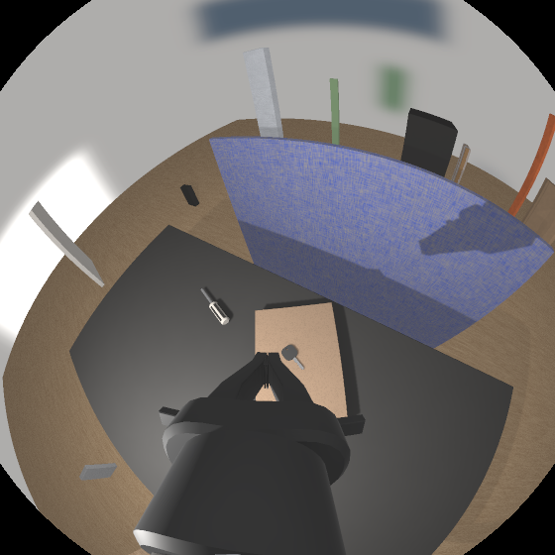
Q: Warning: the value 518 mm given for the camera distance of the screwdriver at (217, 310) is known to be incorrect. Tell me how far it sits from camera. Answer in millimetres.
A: Looks like 466 mm.
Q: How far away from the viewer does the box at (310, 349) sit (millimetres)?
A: 379 mm from the camera.
